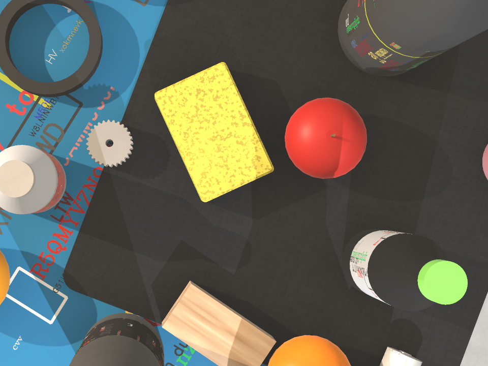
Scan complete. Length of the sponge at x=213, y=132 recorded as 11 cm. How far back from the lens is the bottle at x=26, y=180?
82.1 cm
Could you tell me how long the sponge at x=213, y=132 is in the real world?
11 cm
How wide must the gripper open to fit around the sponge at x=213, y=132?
7.3 cm
